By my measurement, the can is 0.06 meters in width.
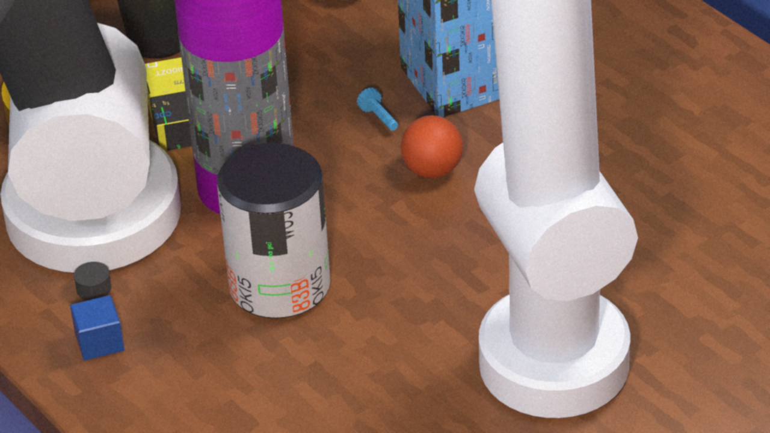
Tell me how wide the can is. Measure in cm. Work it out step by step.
Real size ≈ 6.0 cm (from the question)
So the width is 6.0 cm.
